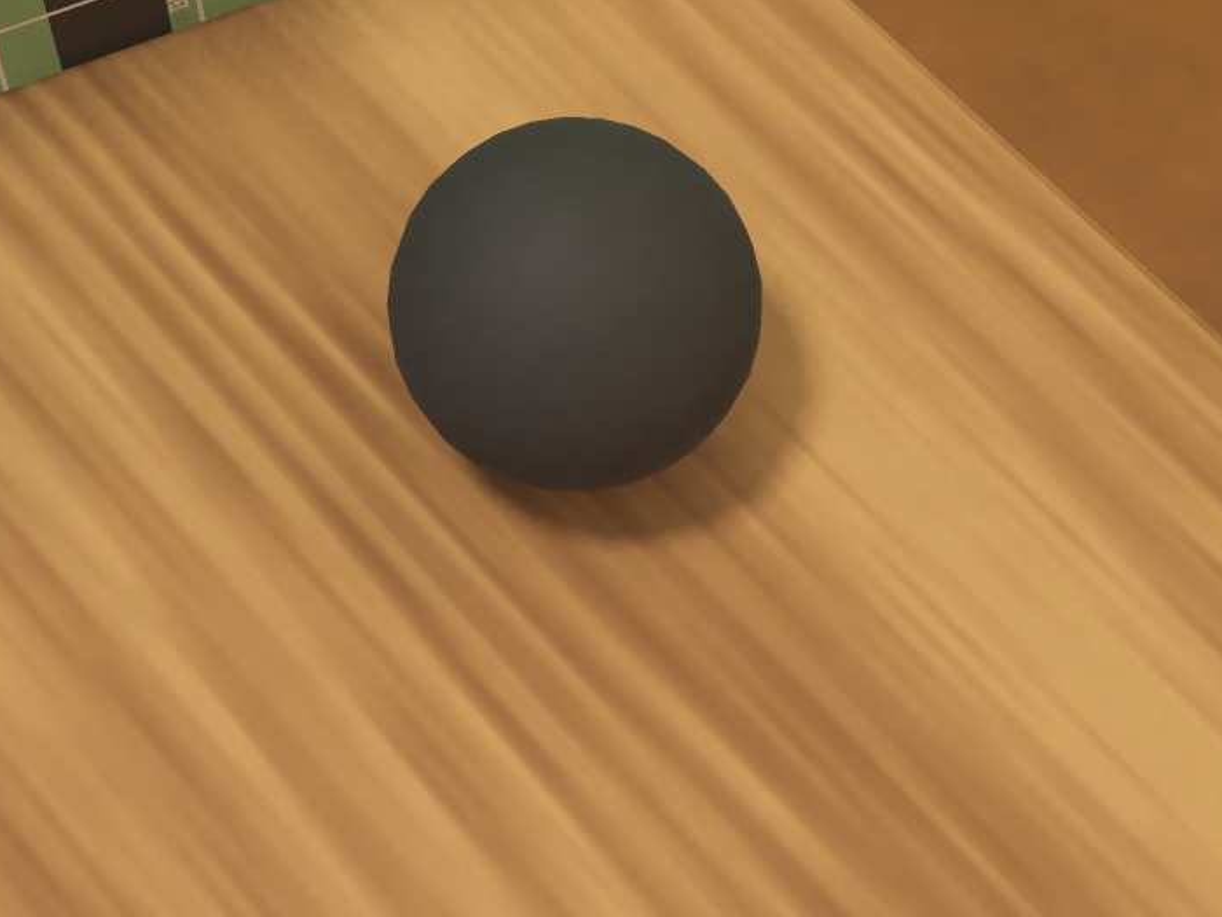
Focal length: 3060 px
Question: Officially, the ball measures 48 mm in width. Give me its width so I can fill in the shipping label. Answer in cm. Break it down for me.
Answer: True size ≈ 4.8 cm, as given
So the width is 4.8 cm.
